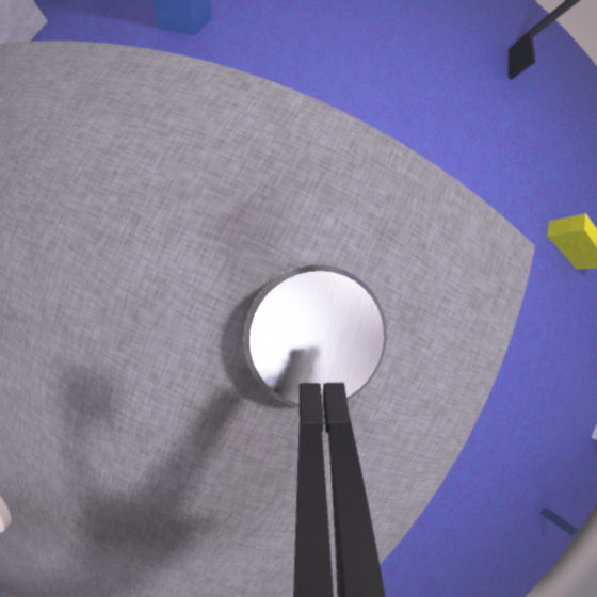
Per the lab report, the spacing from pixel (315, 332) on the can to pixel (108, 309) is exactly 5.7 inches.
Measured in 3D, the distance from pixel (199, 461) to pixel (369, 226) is 8.4 inches.
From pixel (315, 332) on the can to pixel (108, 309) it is 5.7 inches.
